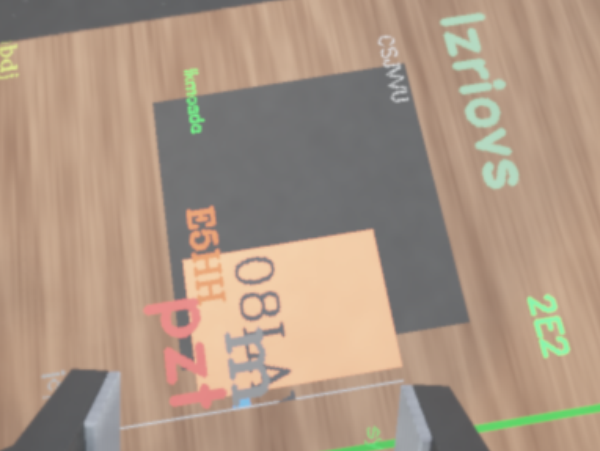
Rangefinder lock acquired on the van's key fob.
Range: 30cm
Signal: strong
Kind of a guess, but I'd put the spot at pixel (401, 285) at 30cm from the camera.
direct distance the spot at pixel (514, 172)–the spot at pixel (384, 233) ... 5.4cm
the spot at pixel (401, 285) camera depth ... 23cm
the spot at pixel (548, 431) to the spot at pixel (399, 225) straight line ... 8.2cm
